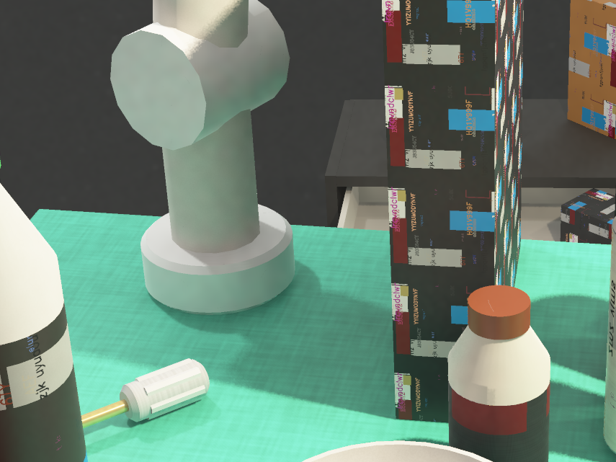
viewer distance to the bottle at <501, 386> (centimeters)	72.3
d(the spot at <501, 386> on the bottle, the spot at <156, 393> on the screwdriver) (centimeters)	21.1
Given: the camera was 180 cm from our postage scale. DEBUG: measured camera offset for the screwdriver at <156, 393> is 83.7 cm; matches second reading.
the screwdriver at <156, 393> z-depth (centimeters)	83.7
